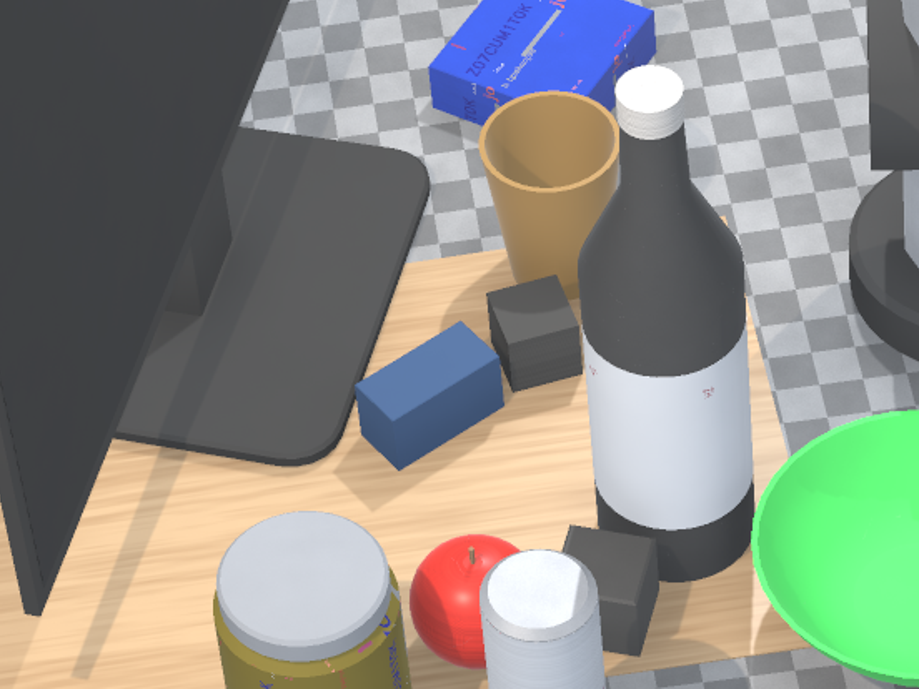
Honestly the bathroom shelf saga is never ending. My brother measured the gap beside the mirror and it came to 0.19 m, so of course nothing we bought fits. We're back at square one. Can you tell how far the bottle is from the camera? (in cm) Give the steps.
Physical size ≈ 7.4 cm
Edges: (584, 327), (745, 319)
Apparent size = √((745 − 584)² + (327 − 319)²) = 161 px
Focal length ≈ 4700 px
Depth = focal length × physical size / apparent size = 4700 × 7.4 / 161 = 216.0 cm
